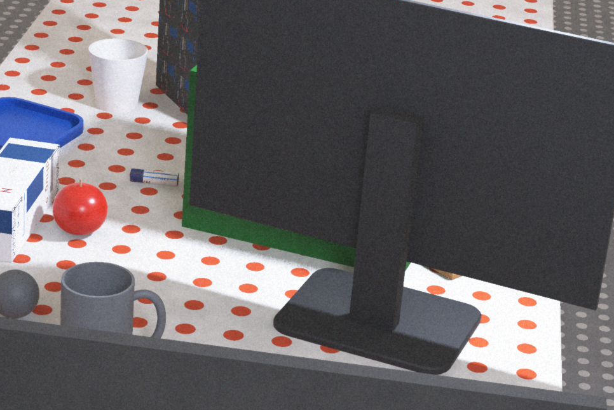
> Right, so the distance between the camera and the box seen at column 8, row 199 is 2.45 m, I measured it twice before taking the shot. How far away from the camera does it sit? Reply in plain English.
The depth is 2.45 m.
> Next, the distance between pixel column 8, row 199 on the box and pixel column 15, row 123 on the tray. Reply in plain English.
It comes to 0.45 m.
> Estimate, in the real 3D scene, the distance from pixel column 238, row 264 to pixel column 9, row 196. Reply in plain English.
Straight line: 0.34 m.
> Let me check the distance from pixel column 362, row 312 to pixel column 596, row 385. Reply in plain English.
1.92 m
